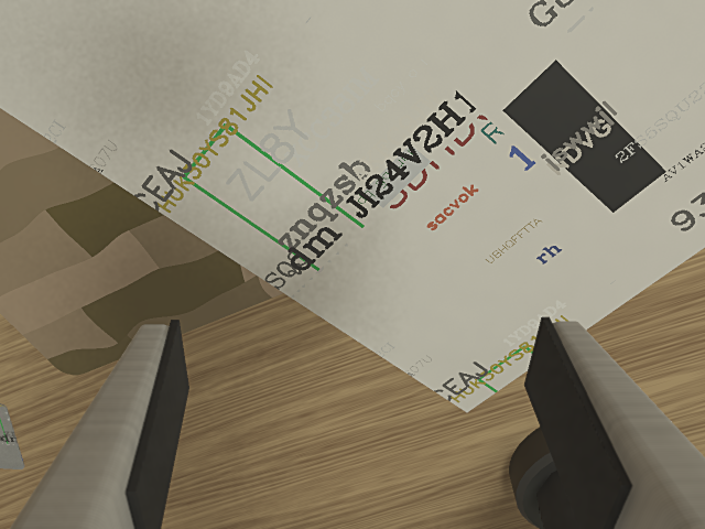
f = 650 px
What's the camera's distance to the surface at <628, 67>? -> 237 millimetres
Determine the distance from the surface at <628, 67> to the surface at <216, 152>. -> 155 millimetres
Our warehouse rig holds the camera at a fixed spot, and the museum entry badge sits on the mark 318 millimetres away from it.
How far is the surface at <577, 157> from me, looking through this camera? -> 257 millimetres
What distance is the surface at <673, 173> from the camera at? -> 263 millimetres
